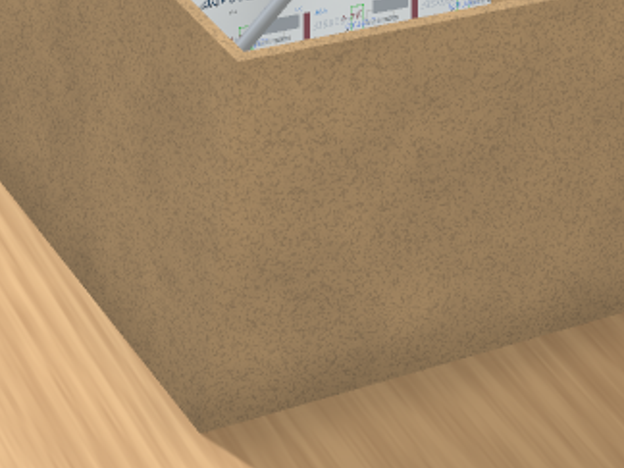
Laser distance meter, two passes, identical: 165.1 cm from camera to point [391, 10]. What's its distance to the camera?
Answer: That's 165.1 cm.
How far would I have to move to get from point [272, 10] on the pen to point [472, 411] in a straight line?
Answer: Straight line: 32.2 cm.
